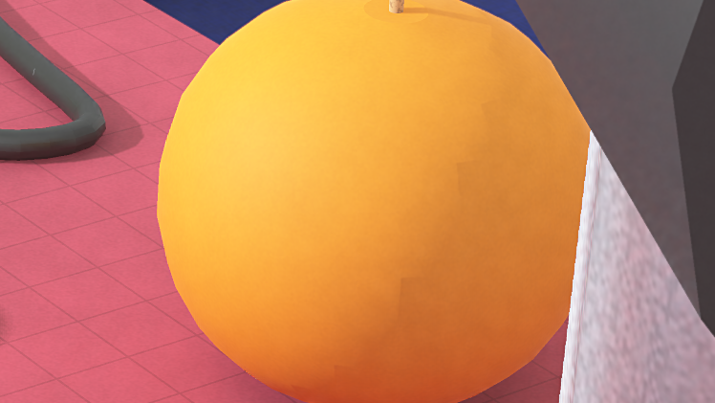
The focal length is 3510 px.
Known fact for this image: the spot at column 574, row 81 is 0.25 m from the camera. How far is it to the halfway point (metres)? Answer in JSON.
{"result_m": 0.125}
